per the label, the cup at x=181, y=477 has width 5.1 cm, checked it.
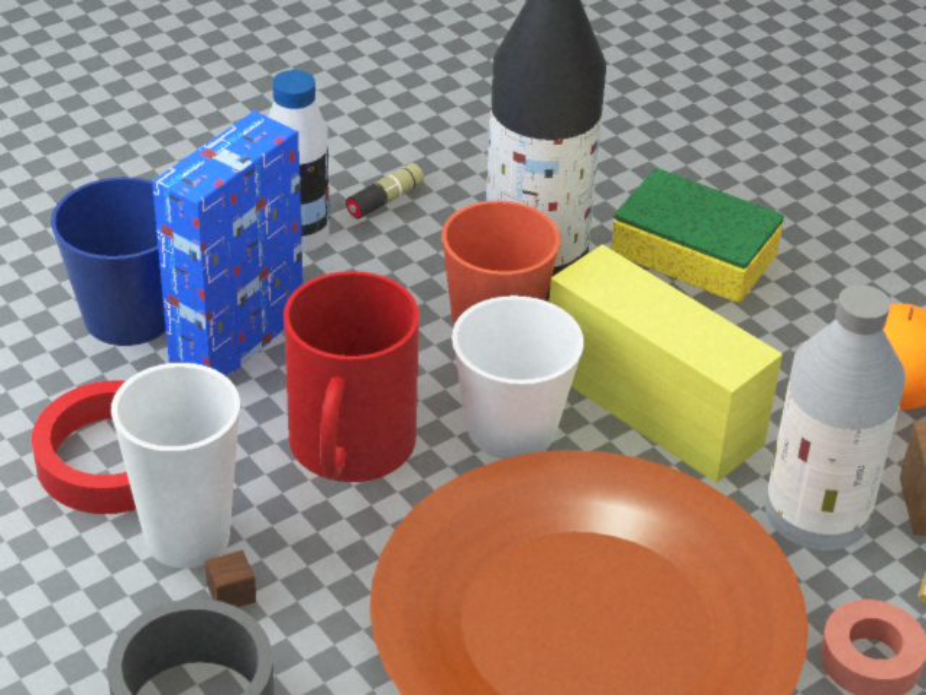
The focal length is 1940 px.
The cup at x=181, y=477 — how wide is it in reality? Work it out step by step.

Physical size ~ 5.1 cm (from the question)
There's nothing to calculate: the width is 5.1 cm.
